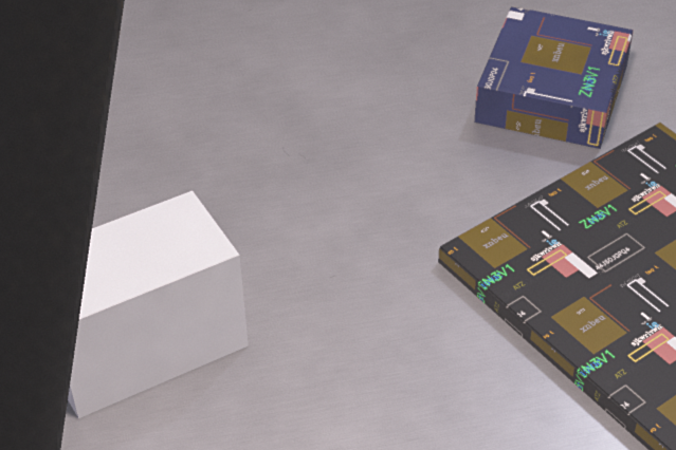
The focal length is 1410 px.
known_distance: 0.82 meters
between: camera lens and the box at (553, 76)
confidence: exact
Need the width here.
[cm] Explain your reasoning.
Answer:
Depth ≈ 82.0 cm (from the question)
Edges: (487, 62), (618, 89)
Size in pixels = √((618 − 487)² + (89 − 62)²) = 134 px
Actual size = depth × size in pixels ÷ focal length = 82.0 × 134 ÷ 1410 = 7.8 cm
